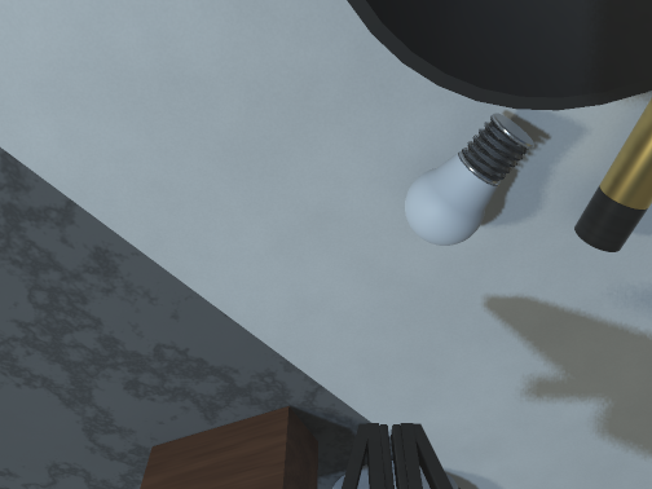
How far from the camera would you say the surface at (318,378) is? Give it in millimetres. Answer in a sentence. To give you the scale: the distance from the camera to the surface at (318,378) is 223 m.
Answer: Roughly 223 mm. The 223 m figure must have the wrong number or unit.
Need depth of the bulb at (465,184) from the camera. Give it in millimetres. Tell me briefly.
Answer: Close to 146 mm.
